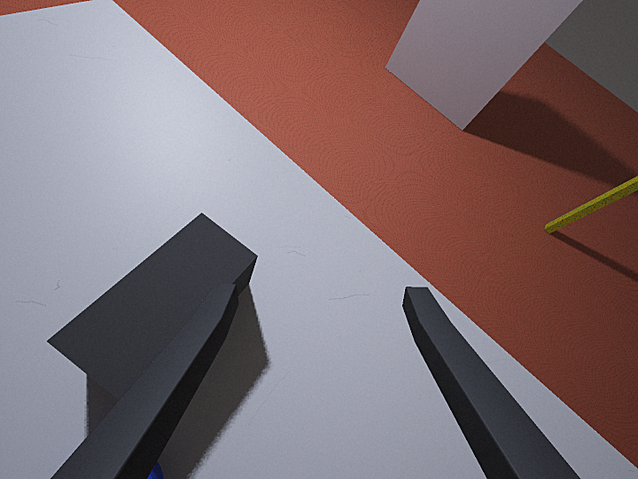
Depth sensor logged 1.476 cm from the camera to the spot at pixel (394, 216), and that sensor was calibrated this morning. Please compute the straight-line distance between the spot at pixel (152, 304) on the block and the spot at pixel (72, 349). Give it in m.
About 0.04 metres apart.
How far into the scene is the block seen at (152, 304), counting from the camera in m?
0.173 metres from the camera.
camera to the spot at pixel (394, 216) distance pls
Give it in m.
It looks closer to 1.476 metres, so I'd double-check that 1.476 cm.
